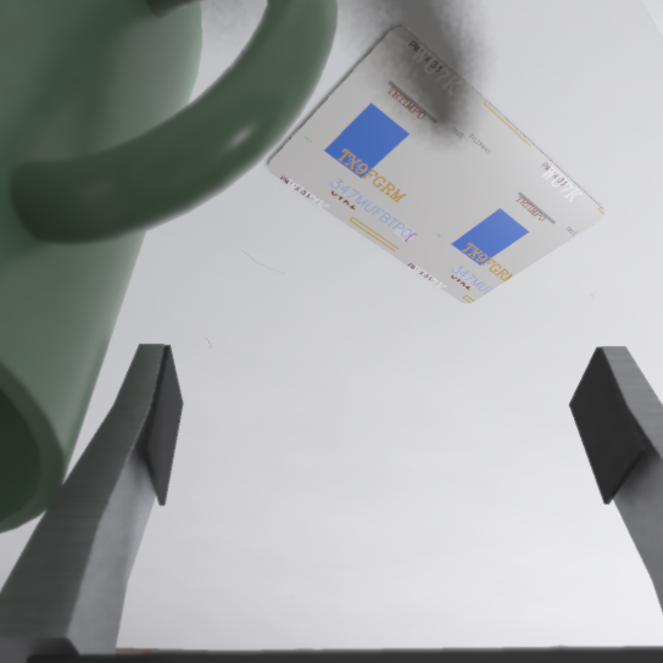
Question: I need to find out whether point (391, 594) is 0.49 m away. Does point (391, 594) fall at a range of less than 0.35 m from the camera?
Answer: no

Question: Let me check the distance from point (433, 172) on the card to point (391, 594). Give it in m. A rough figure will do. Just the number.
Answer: 0.37

